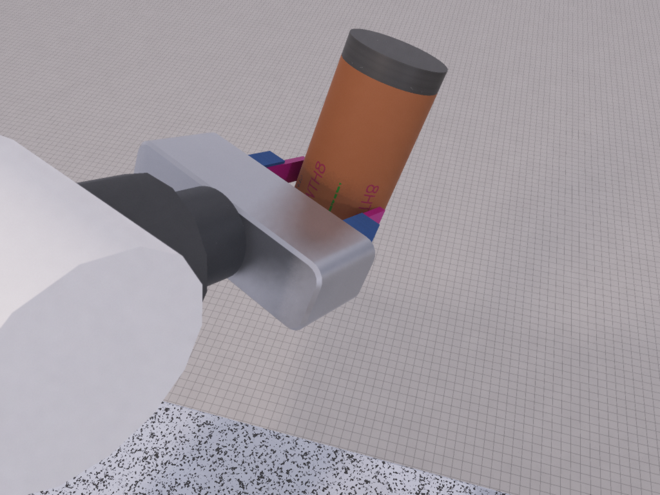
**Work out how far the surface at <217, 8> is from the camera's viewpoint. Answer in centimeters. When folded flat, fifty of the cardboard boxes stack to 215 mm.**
around 307.4 centimeters

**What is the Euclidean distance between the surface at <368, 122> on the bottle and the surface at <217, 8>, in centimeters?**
around 300.6 centimeters

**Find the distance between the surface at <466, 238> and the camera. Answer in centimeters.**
around 199 centimeters

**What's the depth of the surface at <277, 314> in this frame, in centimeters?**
around 31.6 centimeters

